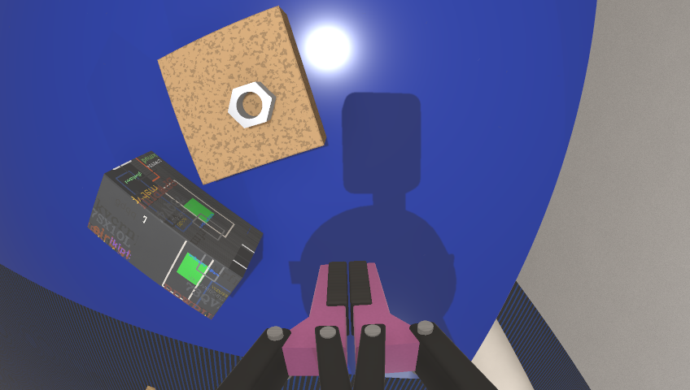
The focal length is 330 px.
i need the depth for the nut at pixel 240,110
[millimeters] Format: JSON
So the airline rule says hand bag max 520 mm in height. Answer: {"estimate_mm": 193}
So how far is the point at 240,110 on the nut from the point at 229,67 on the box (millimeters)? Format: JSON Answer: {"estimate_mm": 31}
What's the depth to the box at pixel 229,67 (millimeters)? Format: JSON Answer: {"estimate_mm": 191}
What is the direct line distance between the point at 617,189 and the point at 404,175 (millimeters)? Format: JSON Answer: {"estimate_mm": 399}
